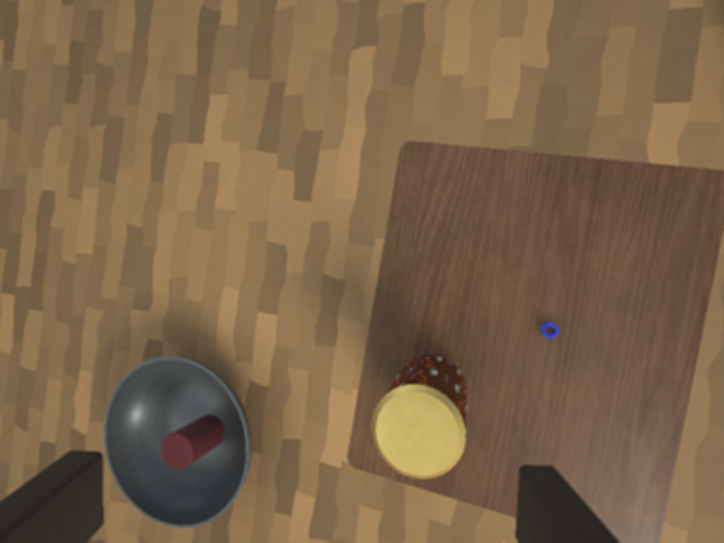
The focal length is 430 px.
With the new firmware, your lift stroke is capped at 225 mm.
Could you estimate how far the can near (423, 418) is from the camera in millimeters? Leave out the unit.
296
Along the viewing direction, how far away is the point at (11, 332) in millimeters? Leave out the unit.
550
